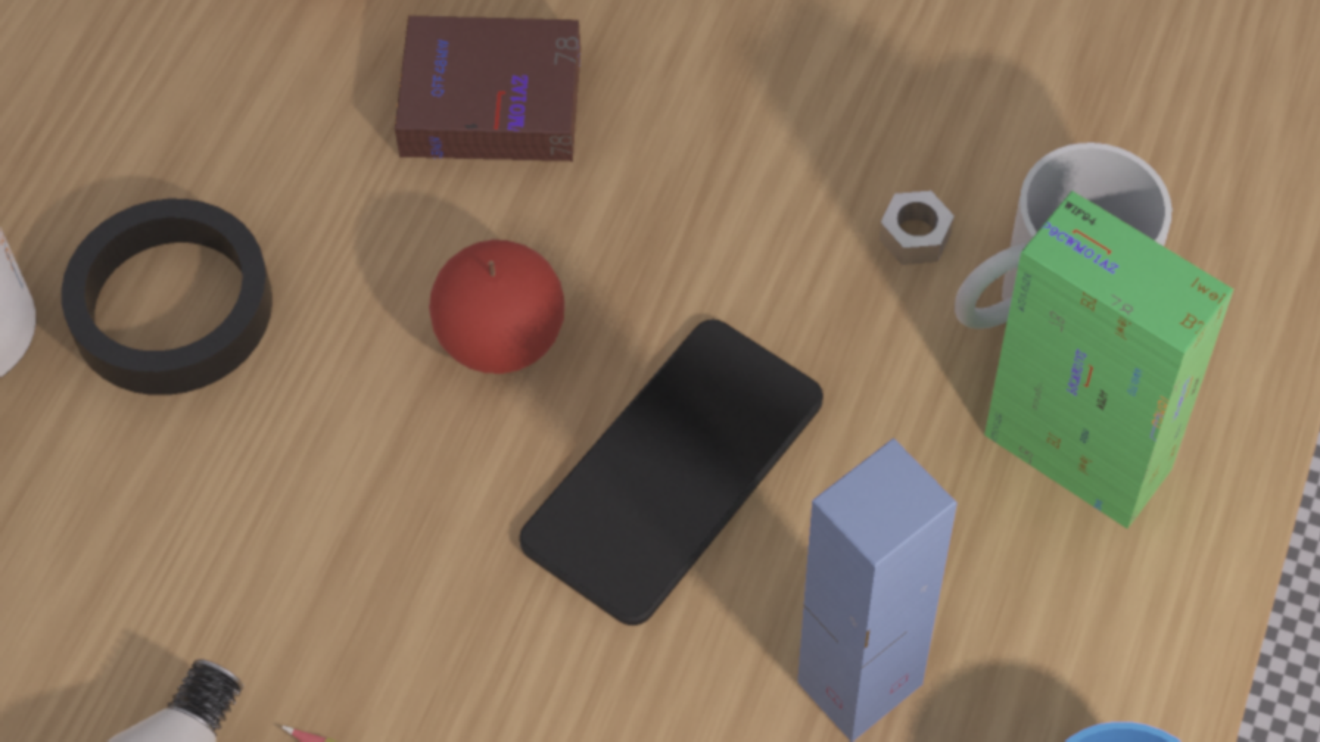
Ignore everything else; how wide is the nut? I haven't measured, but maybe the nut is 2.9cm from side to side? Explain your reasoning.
Distance from the camera: about 124.6 cm
Endpoints: (881, 228), (950, 228)
Size in pixels = 950 - 881 = 69 px
Focal length: about 2490 px
Actual size = distance from the camera * size in pixels / focal length = 124.6 * 69 / 2490 = 3.5 cm
